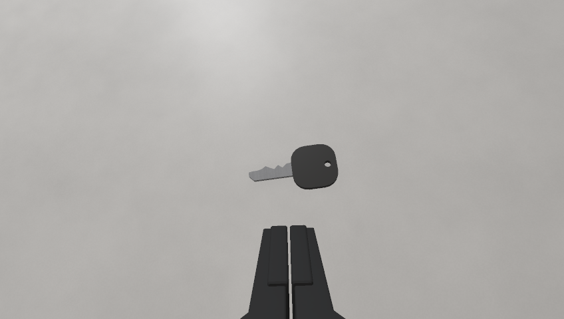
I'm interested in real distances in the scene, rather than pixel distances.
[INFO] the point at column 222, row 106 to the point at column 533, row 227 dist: 198 mm
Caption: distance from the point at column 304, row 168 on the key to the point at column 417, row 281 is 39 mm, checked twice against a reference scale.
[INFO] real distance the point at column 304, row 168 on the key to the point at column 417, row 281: 39 mm
